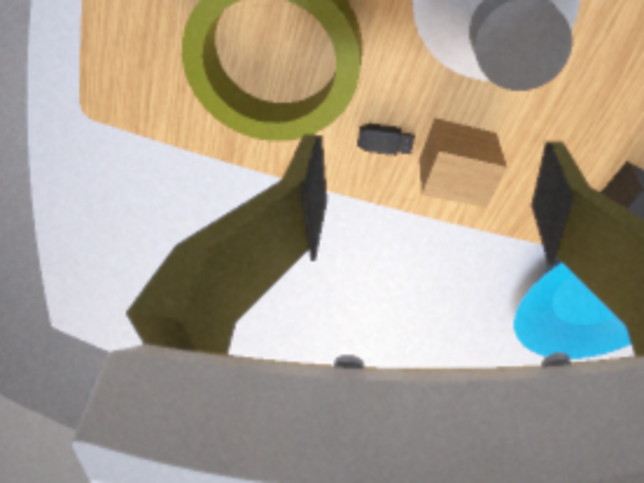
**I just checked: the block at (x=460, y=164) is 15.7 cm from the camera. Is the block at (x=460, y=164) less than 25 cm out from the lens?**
Yes

